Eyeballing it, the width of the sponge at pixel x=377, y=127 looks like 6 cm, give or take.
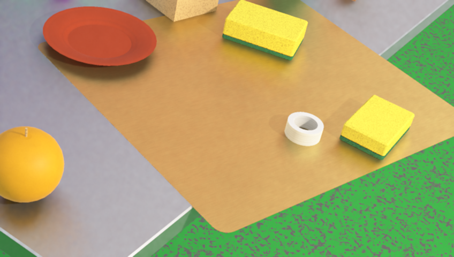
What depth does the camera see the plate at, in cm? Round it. The z-distance from the camera to the plate is 117 cm.
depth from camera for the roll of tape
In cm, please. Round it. The z-distance from the camera to the roll of tape is 104 cm.
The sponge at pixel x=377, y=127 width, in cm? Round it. The width of the sponge at pixel x=377, y=127 is 7 cm.
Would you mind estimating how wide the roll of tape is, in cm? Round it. Measured across, the roll of tape comes to 5 cm.
